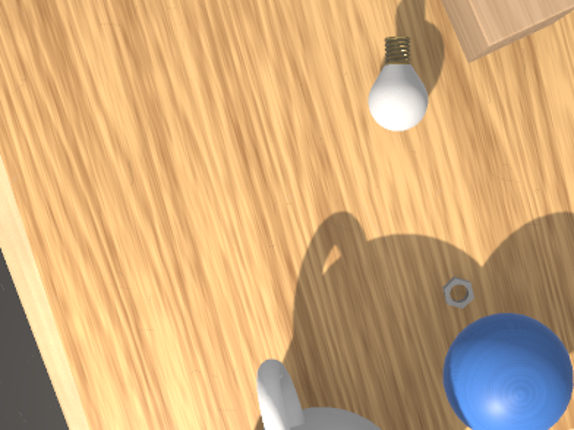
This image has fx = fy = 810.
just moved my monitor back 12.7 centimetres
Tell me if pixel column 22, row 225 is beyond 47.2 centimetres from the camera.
no
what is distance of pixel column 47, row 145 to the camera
39.1 centimetres
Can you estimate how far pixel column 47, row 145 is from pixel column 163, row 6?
8.4 centimetres
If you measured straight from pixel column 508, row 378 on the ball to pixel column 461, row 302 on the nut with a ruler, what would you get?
5.6 centimetres
